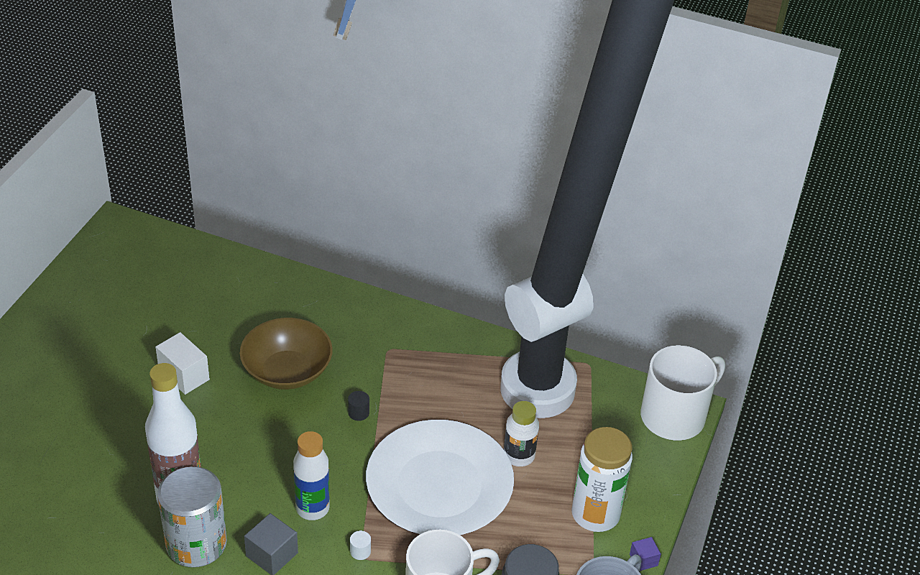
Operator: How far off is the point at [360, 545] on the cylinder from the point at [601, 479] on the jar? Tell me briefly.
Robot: Close to 0.3 metres.
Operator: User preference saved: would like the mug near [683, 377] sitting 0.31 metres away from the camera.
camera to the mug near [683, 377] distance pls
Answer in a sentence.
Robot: The mug near [683, 377] sits about 1.99 metres away.
